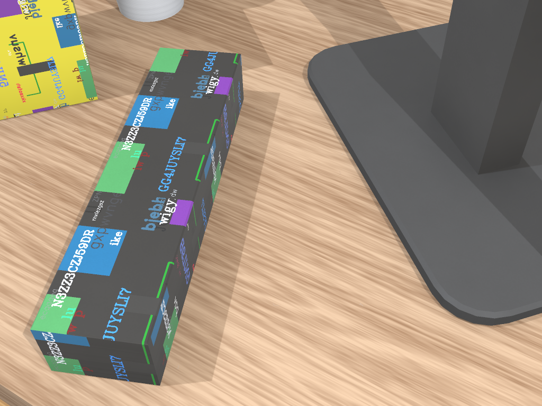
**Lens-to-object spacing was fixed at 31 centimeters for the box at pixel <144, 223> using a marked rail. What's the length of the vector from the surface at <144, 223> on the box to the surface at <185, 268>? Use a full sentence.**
The straight-line distance between the surface at <144, 223> on the box and the surface at <185, 268> is 2.8 centimeters.

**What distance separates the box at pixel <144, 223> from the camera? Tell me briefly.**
The box at pixel <144, 223> sits 31 centimeters from the camera.

